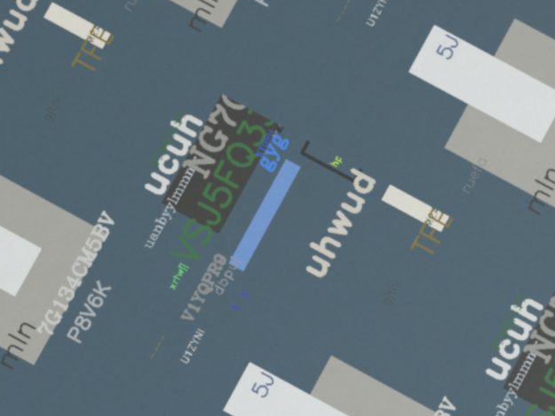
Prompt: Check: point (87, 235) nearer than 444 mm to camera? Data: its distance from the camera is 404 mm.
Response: Yes

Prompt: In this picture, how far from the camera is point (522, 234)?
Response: 404 mm

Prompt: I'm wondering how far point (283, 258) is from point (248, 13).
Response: 32 mm

